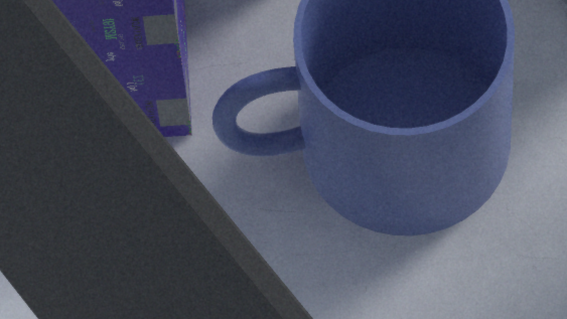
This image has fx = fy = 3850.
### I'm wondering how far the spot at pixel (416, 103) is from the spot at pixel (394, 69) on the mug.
I get 0.018 m.

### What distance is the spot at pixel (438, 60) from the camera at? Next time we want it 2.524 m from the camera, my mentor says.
Approximately 1.65 m.

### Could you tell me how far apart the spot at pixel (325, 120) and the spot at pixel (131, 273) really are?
It comes to 0.313 m.

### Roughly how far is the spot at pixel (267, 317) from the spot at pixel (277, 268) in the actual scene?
Straight line: 0.513 m.

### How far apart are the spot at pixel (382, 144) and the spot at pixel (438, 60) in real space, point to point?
It comes to 0.12 m.

